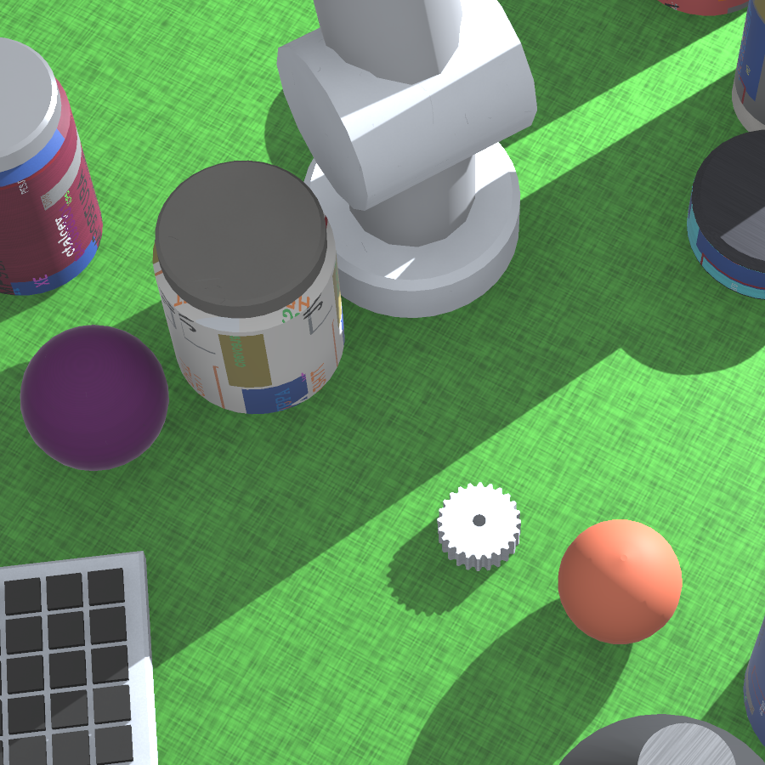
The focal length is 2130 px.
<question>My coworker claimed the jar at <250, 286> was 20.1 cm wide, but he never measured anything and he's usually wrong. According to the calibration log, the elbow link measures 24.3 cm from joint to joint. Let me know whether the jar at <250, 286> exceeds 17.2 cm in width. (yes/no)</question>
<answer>no</answer>
